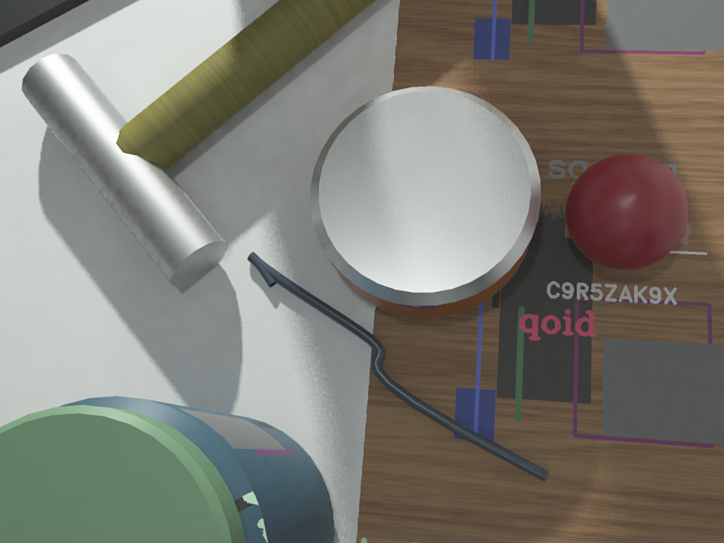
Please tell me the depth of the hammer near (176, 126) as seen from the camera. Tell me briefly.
Estimated at 0.313 meters.
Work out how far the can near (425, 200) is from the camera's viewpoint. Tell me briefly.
0.282 meters, roughly.
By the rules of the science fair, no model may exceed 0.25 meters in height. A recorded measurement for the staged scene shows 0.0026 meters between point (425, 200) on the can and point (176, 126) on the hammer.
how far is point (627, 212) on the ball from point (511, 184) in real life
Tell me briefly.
0.041 meters
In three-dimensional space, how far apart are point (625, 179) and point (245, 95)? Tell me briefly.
Close to 0.154 meters.
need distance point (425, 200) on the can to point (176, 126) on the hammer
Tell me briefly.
About 0.108 meters, going by the photo. Is 0.0026 meters a typo?
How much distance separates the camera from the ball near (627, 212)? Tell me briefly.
Approximately 0.267 meters.
